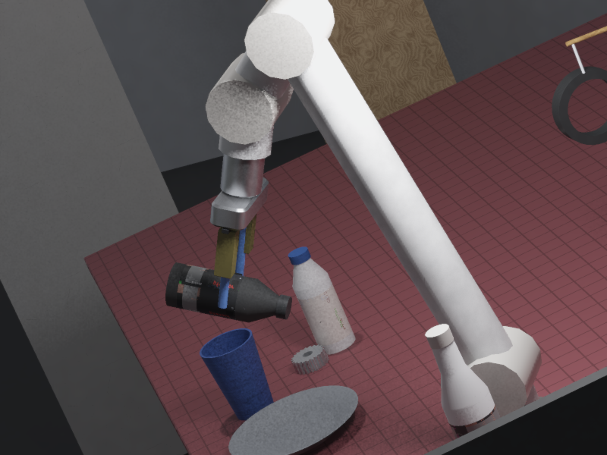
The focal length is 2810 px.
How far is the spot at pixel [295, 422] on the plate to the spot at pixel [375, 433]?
around 0.16 m
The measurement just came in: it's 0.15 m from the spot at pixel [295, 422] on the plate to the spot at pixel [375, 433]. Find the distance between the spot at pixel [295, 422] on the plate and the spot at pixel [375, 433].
0.15 m
